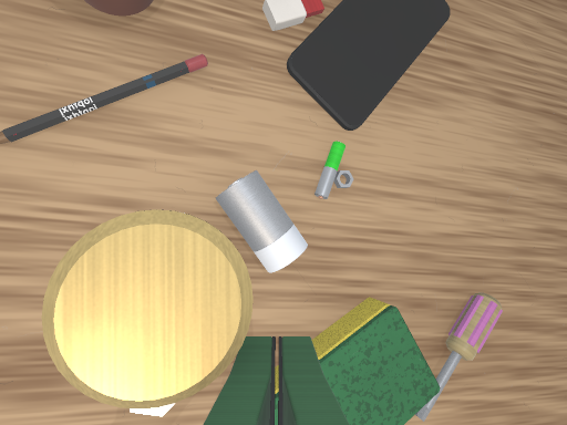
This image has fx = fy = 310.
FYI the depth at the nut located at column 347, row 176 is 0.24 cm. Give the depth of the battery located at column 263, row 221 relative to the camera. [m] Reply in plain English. I'd say 0.194 m.
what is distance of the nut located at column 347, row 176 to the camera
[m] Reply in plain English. I think there's been a mix-up: it looks like 0.245 m, not 0.24 cm.
